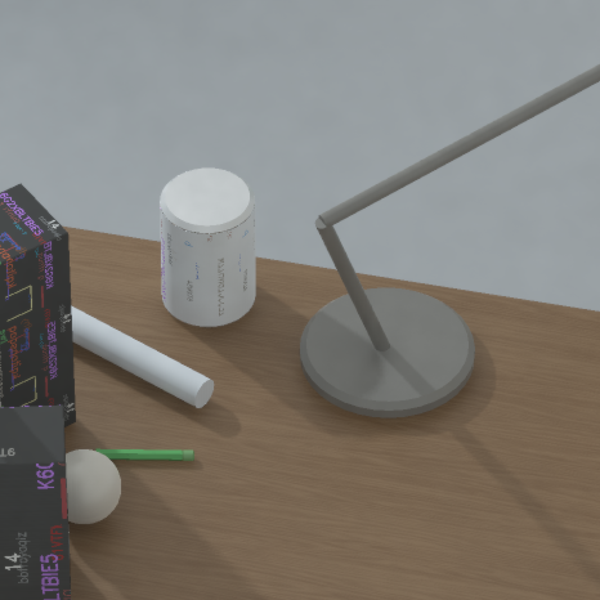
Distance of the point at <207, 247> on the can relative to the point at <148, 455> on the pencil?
0.17 m
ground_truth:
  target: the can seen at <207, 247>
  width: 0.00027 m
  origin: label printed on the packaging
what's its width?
Roughly 0.07 m. The 0.00027 m figure must have the wrong number or unit.
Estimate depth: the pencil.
3.83 m
